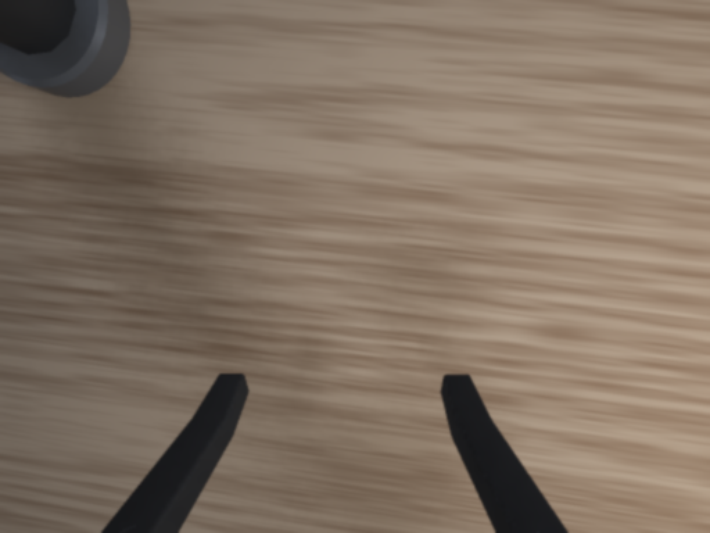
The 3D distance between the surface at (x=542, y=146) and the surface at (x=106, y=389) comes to 0.343 metres.
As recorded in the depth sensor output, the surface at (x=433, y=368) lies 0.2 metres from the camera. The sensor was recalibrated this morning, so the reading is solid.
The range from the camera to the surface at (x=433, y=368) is 0.2 metres.
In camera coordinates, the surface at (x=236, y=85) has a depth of 0.183 metres.
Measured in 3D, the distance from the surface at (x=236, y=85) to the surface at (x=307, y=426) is 0.213 metres.
